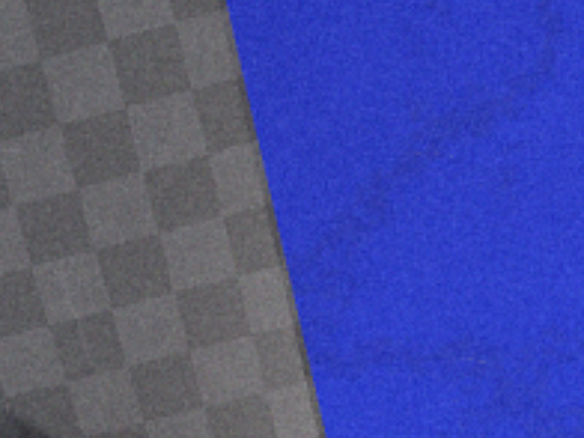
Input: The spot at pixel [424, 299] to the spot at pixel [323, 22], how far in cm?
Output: 31.5
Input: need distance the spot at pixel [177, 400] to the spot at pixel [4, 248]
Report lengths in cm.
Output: 5.8
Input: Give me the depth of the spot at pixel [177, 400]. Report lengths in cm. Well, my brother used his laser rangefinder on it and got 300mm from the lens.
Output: 30
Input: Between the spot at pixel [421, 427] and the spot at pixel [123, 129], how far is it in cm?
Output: 113
